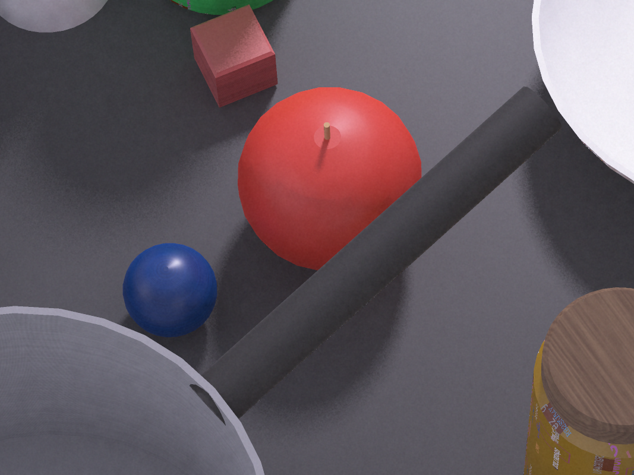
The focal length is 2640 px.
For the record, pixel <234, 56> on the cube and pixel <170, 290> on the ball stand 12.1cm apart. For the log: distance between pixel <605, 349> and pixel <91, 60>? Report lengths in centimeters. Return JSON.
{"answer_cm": 33.3}
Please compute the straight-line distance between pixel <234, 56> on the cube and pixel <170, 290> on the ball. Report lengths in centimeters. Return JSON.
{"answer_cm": 12.1}
